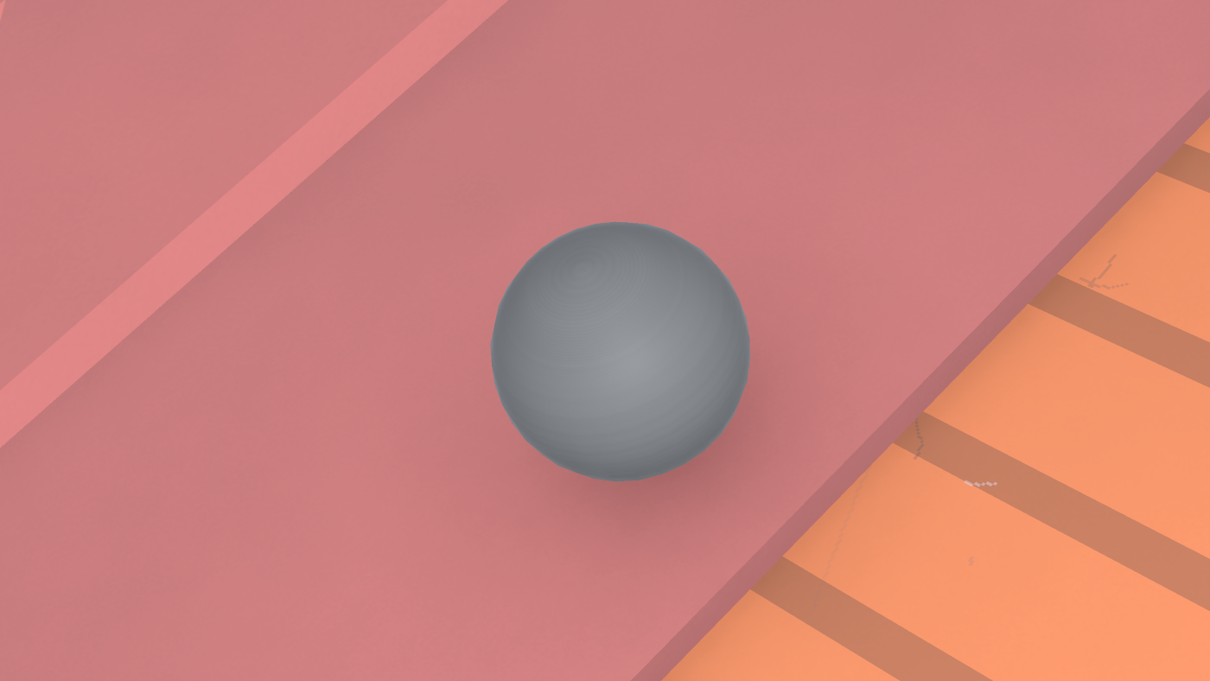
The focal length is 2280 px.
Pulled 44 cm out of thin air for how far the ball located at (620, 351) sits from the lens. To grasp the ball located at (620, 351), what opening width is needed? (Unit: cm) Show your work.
Depth ≈ 37.7 cm
Edges: (528, 260), (711, 442)
Size in pixels = √((711 − 528)² + (442 − 260)²) = 258 px
True size = depth × size in pixels / focal length = 37.7 × 258 / 2280 = 4.3 cm
